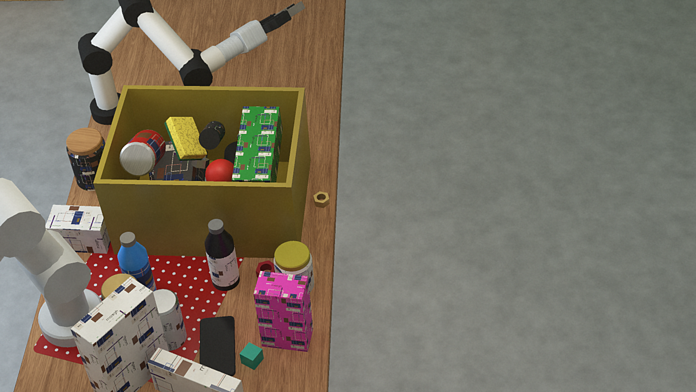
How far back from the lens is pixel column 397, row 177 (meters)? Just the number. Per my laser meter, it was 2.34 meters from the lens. 2.34
